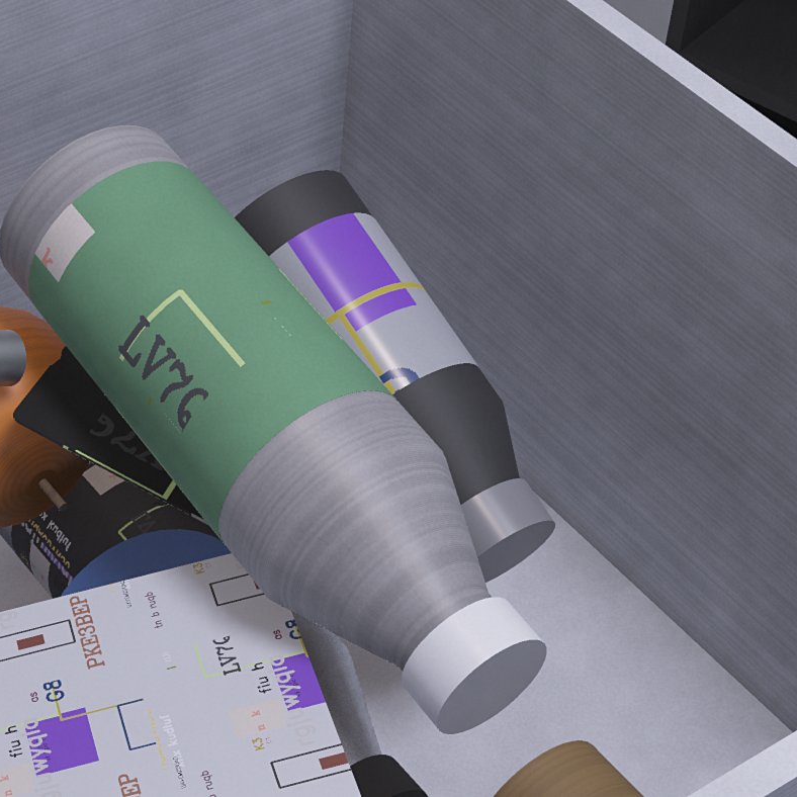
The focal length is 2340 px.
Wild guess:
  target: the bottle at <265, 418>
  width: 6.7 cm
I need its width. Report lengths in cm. 5.2 cm
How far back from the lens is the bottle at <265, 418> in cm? 53.1 cm
